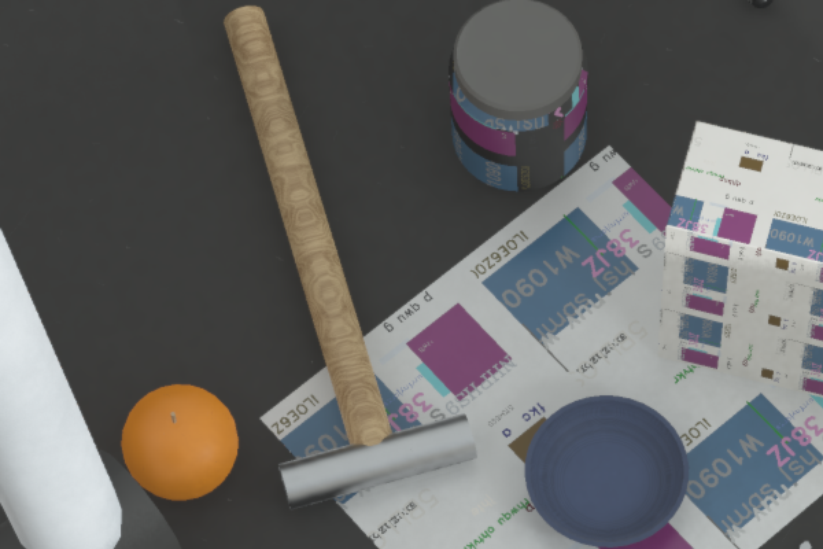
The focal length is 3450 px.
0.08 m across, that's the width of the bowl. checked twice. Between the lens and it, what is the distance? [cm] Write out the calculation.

True size ~ 8.0 cm (as stated)
Edge pixels: (526, 471), (687, 471)
Size in the image = 687 - 526 = 161 px
Distance = focal length * true size / size in the image = 3450 * 8.0 / 161 = 171.4 cm
